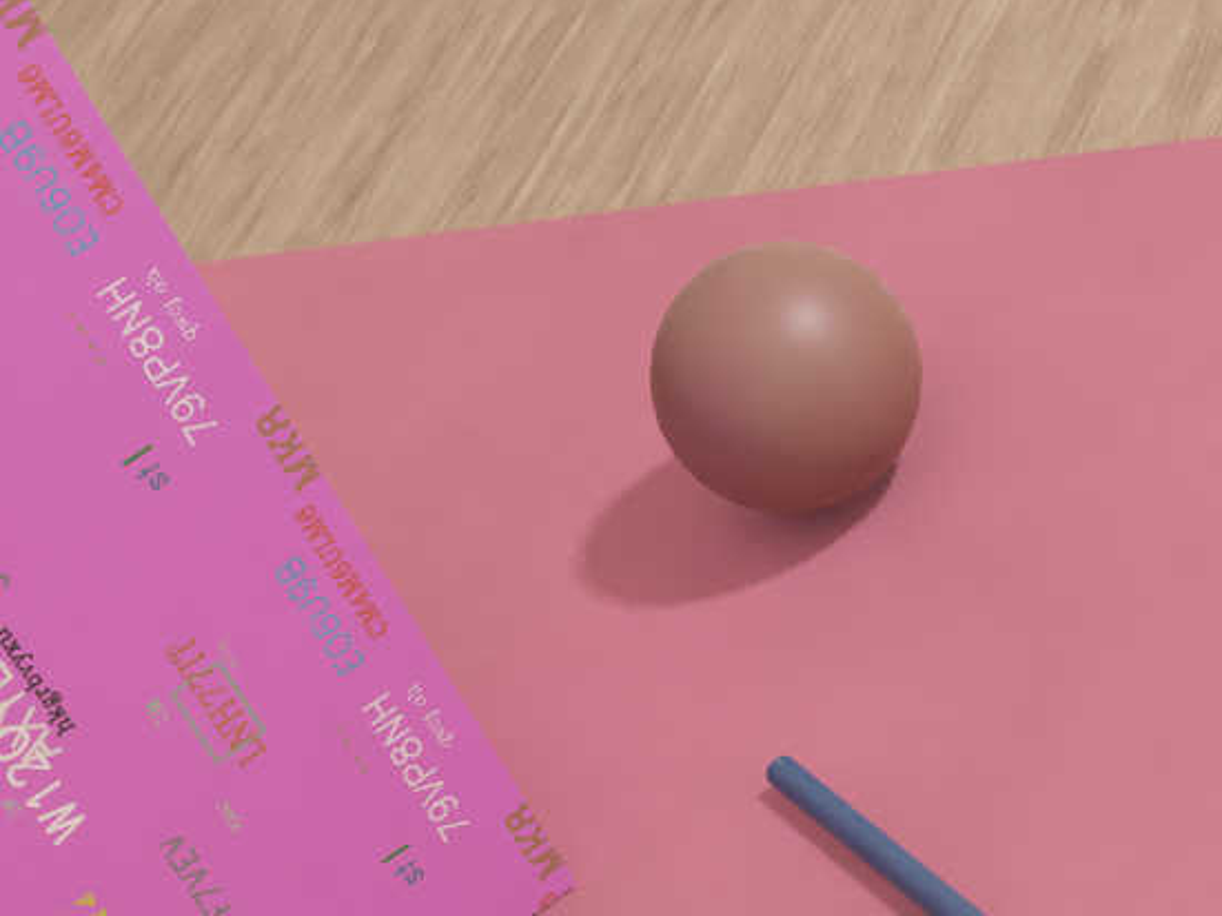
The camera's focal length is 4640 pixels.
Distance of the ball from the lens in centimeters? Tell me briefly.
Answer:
71cm or so.
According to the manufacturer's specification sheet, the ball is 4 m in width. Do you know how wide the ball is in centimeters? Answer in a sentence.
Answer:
4 m can't be right. It looks like about 4cm.
